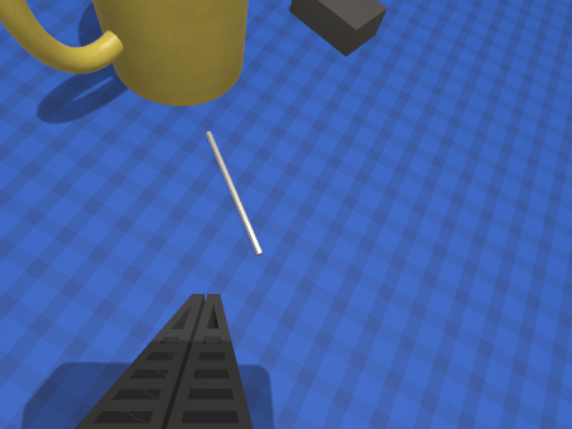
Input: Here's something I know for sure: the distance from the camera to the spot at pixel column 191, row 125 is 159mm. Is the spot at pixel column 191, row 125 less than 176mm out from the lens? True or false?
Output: true
